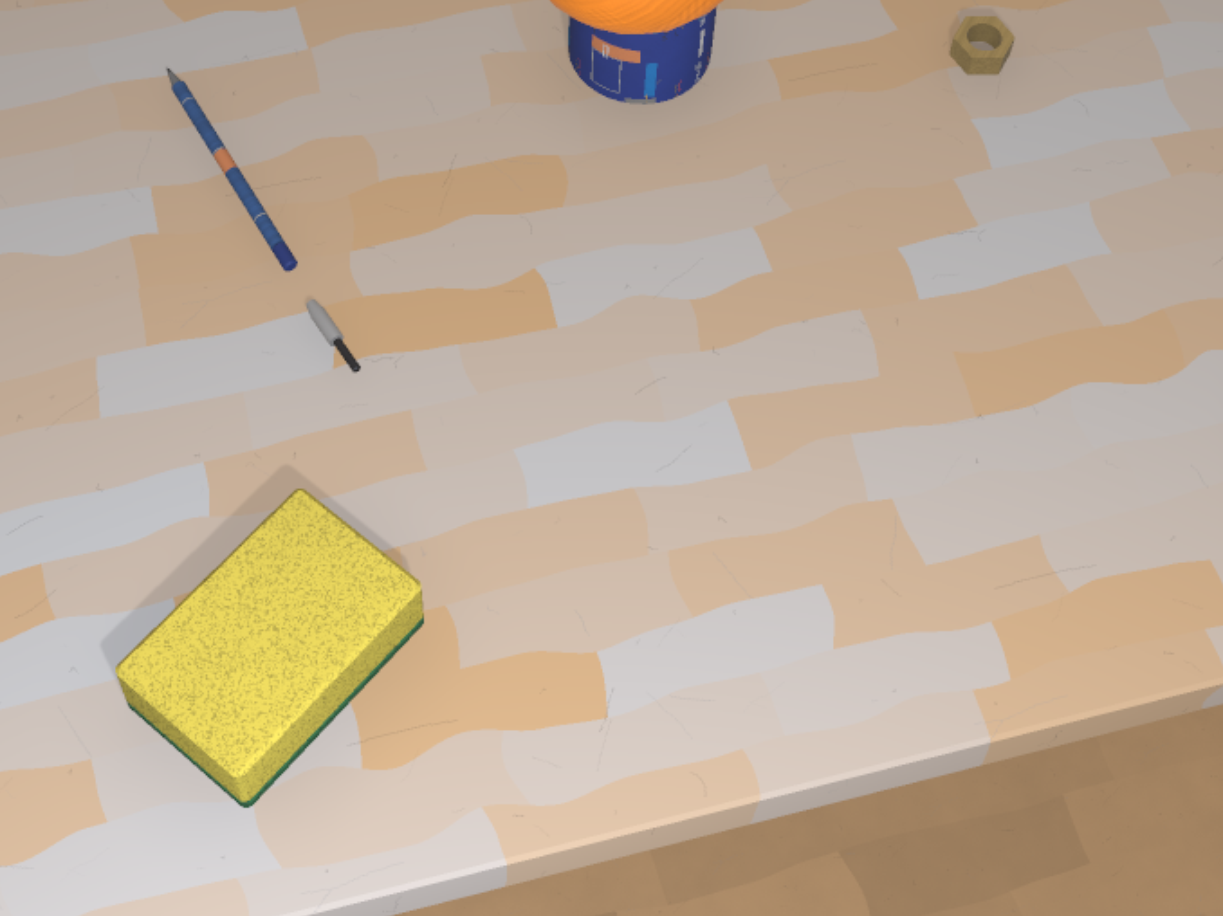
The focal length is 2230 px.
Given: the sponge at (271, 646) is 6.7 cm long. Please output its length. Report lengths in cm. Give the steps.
Actual span ≈ 6.7 cm (as stated)
No estimate is needed, so the answer is 6.7 cm.
